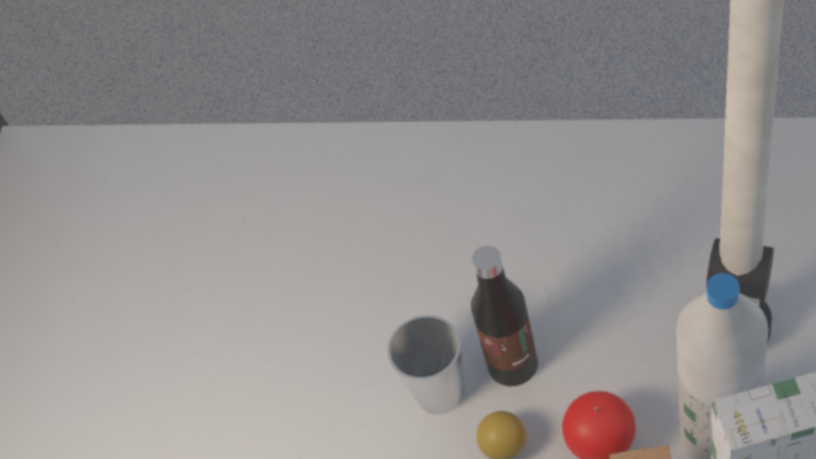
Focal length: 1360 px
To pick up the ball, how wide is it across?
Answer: 0.05 m.
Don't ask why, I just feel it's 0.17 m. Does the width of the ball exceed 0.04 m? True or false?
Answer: True.
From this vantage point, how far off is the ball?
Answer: 1.49 m.
